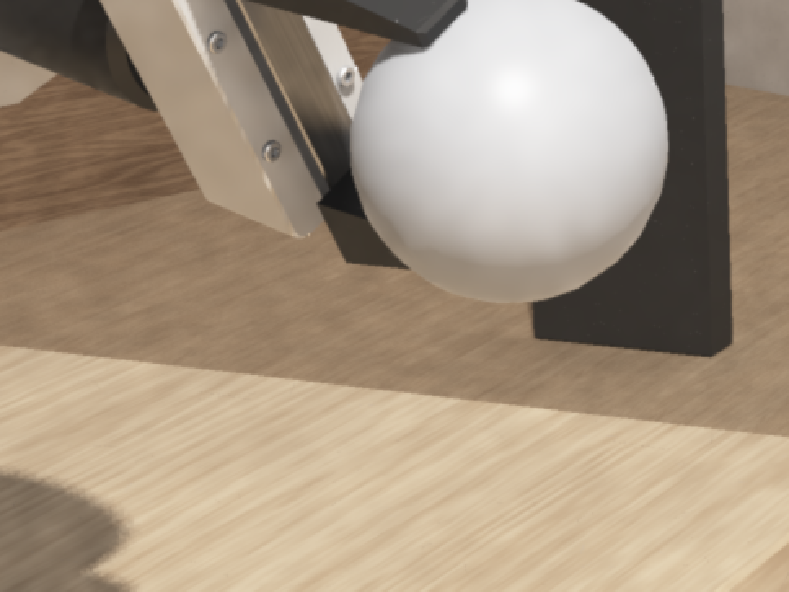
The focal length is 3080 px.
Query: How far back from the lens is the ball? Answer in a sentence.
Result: It's about 61.6 centimeters away.
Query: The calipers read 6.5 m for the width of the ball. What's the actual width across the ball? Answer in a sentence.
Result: I think there's been a mix-up: it looks like 6.5 centimeters, not 6.5 m.
